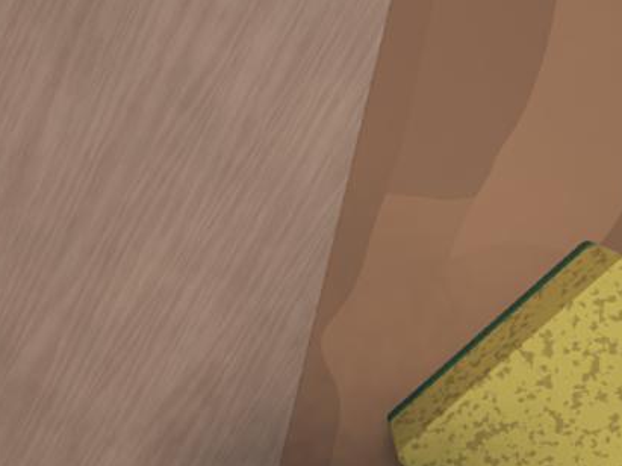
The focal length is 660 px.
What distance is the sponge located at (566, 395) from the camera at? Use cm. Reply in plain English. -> Its depth is about 23.5 cm.
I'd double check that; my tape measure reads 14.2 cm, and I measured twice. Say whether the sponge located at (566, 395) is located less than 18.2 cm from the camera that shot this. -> yes
